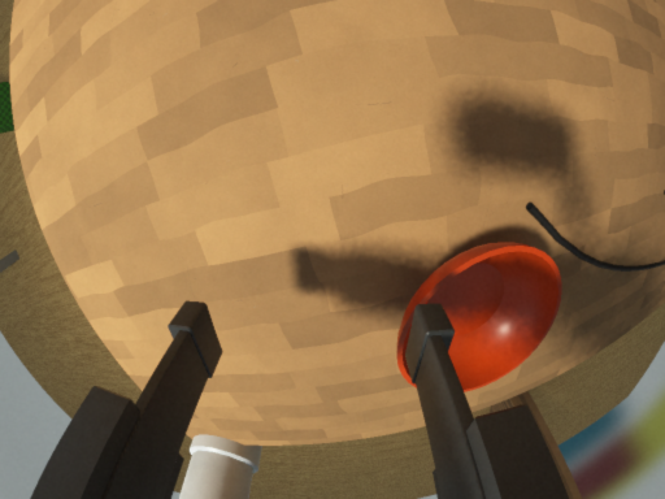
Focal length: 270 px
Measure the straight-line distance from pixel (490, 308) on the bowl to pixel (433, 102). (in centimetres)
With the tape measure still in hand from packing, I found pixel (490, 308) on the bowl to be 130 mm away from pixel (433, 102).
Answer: That's given as 13 centimeters.
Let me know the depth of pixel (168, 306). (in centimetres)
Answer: Depth: 15.6 centimeters.
